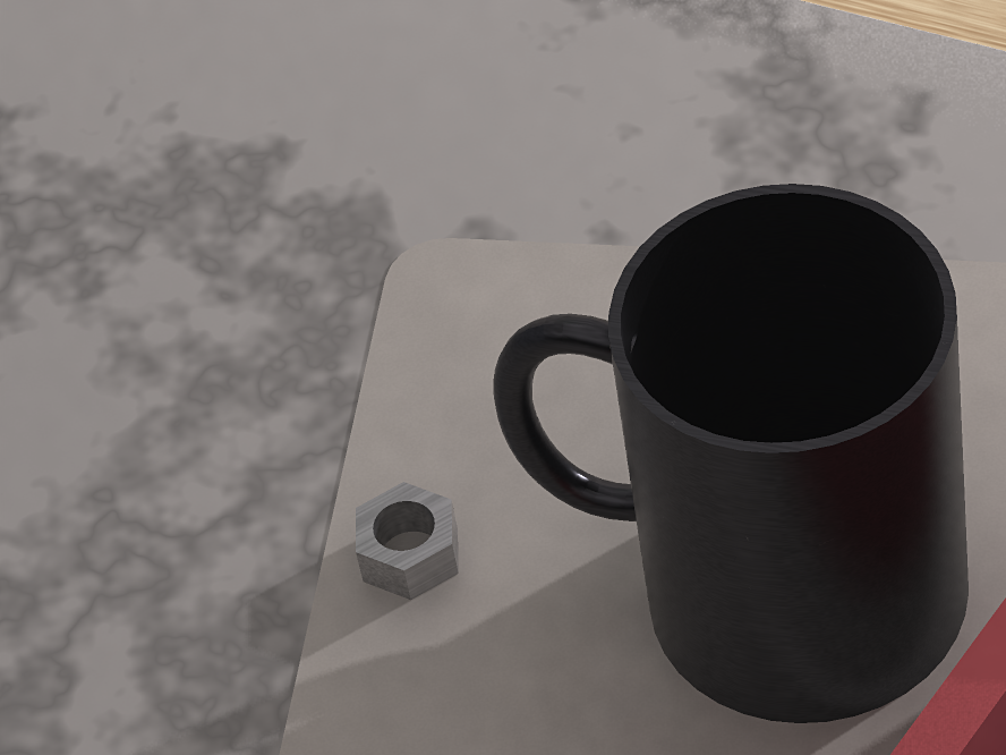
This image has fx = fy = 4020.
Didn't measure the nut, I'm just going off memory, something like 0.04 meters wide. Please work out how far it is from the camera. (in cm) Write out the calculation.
True size: about 2.7 cm
Opposite edges: (355, 542), (456, 539)
Size in pixels = sqrt((456 - 355)^2 + (542 - 539)^2) = 101 px
Distance from the camera = focal length * true size / size in pixels = 4020 * 2.7 / 101 = 107.5 cm
